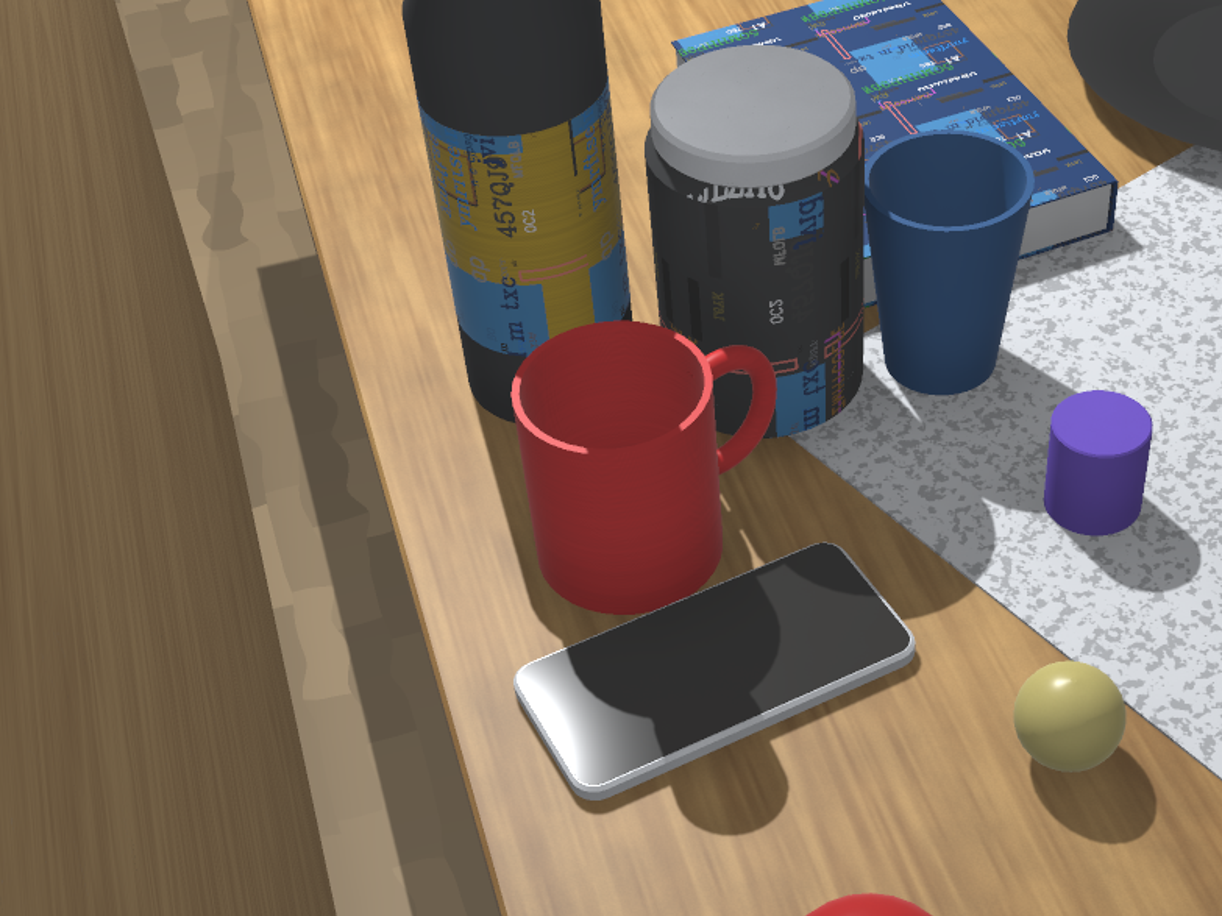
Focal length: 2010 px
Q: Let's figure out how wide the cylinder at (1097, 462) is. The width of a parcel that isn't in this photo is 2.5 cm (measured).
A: 3.8 cm
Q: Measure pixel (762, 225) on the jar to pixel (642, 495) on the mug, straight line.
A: 11.6 cm
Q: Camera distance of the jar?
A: 77.4 cm
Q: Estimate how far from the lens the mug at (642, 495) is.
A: 75.2 cm
